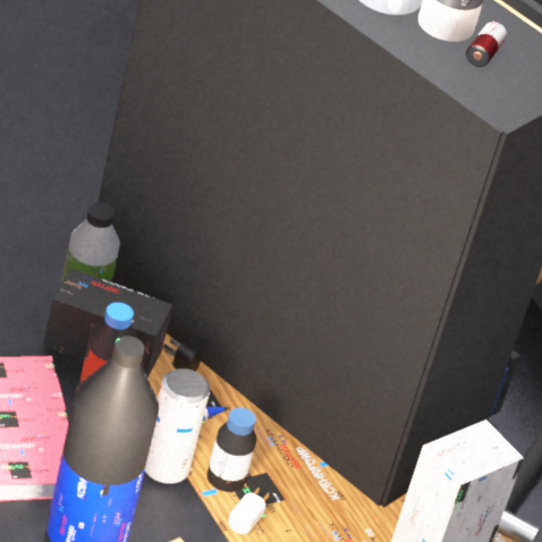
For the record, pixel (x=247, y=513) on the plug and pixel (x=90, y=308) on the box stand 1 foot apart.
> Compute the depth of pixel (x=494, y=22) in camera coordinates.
~9.2 feet
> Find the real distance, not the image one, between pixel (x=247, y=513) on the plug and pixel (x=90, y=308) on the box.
1 foot
